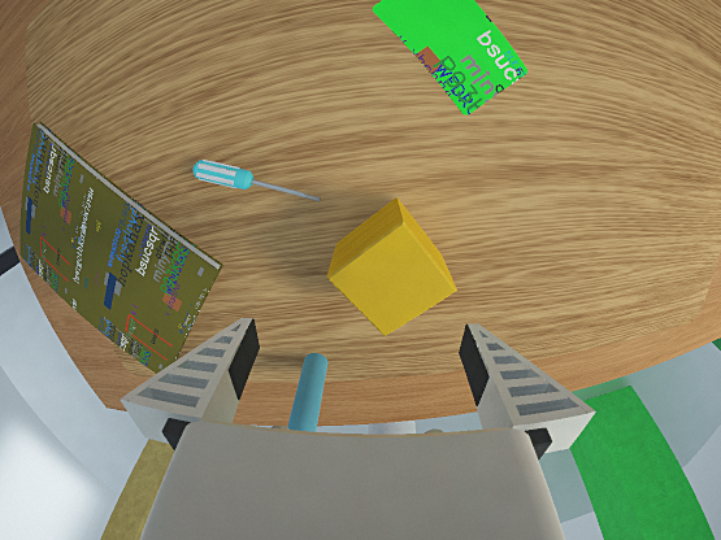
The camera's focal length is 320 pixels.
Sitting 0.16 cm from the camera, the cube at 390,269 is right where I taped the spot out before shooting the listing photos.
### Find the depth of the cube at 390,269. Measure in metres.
I think there's been a mix-up: it looks like 0.16 m, not 0.16 cm.

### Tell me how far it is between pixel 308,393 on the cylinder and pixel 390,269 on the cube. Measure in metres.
The distance is about 0.114 m.

